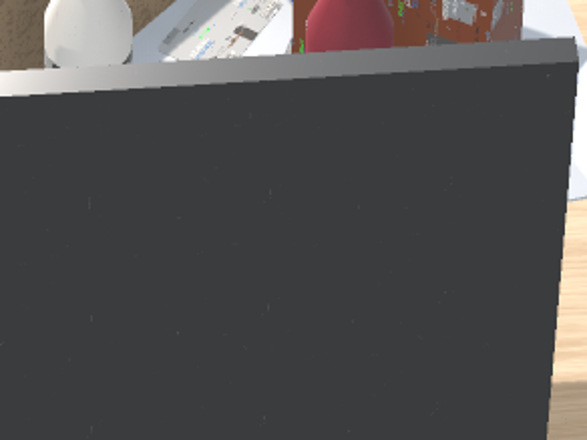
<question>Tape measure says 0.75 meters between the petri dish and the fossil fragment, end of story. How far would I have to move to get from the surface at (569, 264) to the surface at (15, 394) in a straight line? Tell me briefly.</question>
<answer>About 1.42 meters.</answer>
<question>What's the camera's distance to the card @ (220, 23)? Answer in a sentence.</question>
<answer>It's 4.1 meters away.</answer>
